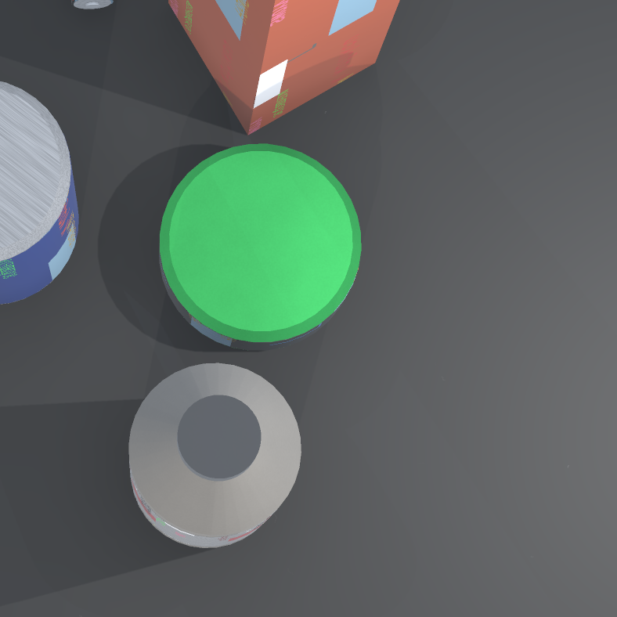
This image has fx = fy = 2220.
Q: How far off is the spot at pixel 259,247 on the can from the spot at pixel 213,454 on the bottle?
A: ~16 cm
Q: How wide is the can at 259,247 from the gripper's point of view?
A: ~8.4 cm
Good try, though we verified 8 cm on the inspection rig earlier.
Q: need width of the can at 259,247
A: 8 cm
